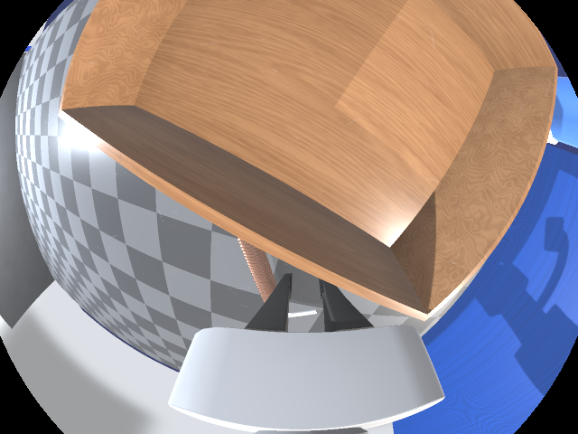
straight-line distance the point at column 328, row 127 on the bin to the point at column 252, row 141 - 47 mm
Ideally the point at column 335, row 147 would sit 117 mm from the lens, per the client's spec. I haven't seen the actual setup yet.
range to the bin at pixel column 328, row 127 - 106 mm
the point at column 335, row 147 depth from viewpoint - 111 mm
